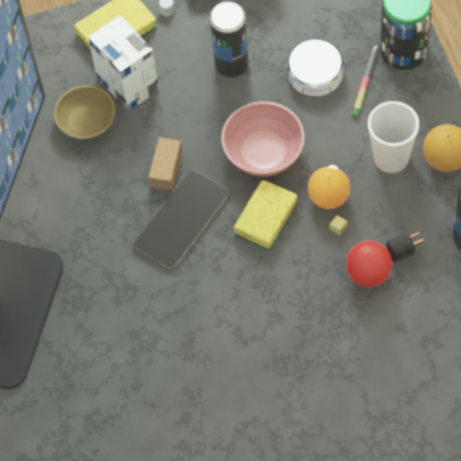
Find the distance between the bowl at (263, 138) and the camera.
2.77 metres
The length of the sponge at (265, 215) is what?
0.09 metres
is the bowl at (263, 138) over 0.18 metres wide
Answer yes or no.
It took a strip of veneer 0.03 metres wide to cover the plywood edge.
no
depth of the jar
2.72 metres
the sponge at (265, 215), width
0.06 metres
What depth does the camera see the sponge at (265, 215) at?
2.69 metres
